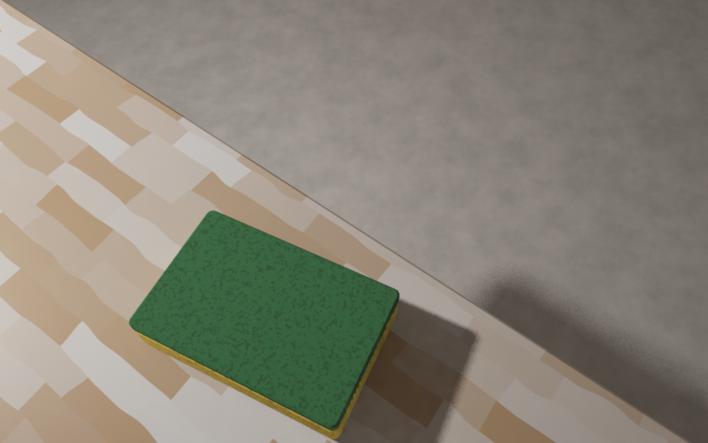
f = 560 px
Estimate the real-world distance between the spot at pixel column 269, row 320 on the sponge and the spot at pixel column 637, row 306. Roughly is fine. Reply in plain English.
Approximately 39 inches.
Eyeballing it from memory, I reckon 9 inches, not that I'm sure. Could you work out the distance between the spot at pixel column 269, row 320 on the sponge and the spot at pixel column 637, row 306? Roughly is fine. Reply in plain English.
Looks like 39 inches.
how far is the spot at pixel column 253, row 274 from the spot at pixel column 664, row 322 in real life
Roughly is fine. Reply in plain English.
Around 40 inches.
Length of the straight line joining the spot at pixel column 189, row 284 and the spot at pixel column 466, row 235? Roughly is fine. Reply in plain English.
The distance is about 37 inches.
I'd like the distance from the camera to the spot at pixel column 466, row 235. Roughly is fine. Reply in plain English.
The spot at pixel column 466, row 235 sits about 45 inches away.
